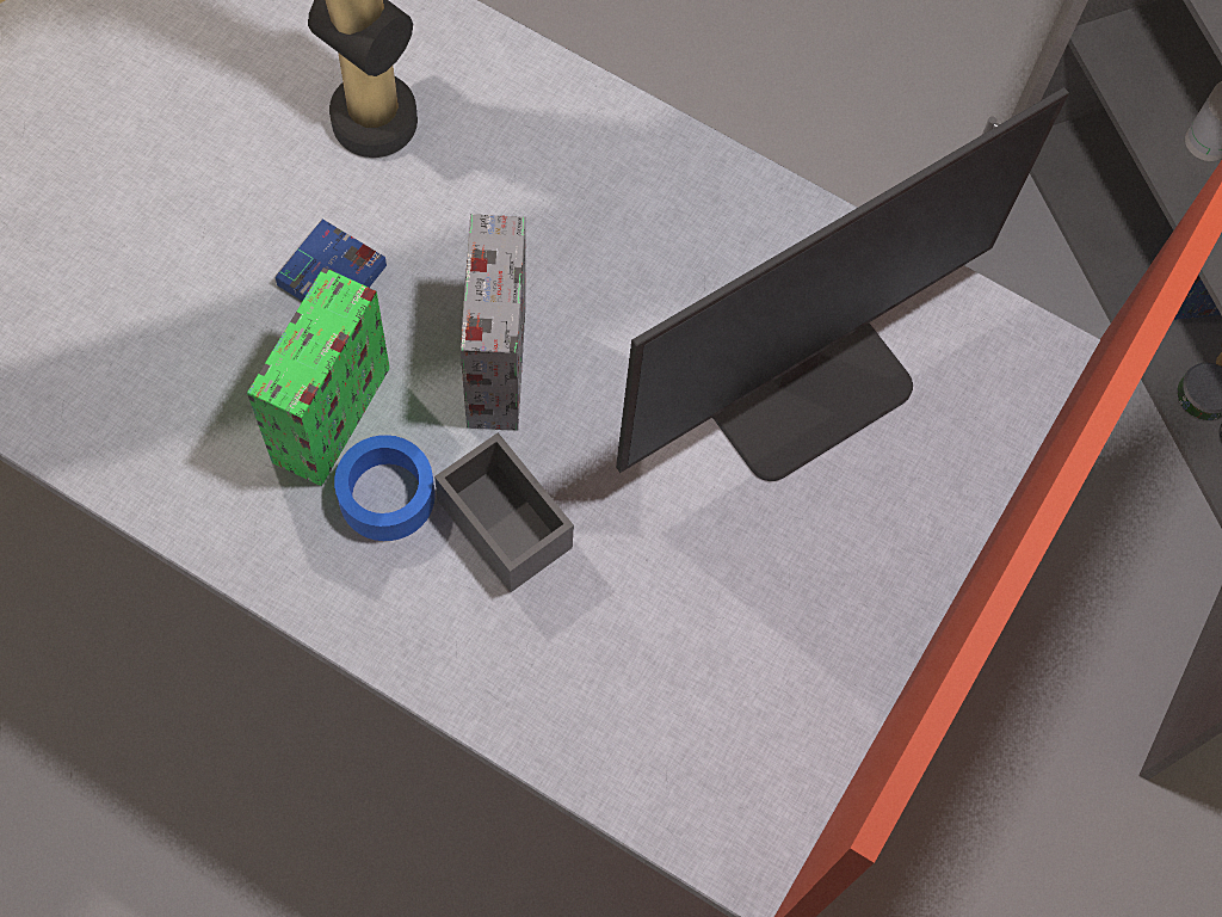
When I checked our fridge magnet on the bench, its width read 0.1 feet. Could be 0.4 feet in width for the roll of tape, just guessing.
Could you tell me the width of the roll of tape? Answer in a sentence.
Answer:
The span of the roll of tape from edge to edge is 0.3 feet.
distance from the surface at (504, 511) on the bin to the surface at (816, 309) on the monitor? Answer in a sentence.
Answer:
The 3D distance between the surface at (504, 511) on the bin and the surface at (816, 309) on the monitor comes to 1.4 feet.
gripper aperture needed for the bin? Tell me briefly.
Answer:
The bin measures 0.3 feet across.
